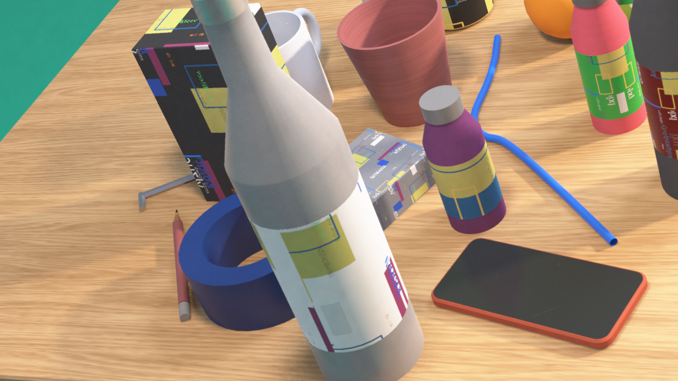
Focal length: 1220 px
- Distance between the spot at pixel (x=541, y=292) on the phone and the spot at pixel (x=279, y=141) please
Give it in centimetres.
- 23.4 cm
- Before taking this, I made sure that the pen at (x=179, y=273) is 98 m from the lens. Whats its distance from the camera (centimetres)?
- About 98 cm, going by the photo. Is 98 m a typo?
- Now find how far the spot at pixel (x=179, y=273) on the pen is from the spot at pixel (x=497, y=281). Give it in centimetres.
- 27 cm
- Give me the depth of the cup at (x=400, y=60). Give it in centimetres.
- 99.8 cm
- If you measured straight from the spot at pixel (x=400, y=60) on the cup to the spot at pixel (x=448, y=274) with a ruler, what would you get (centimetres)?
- 20.9 cm
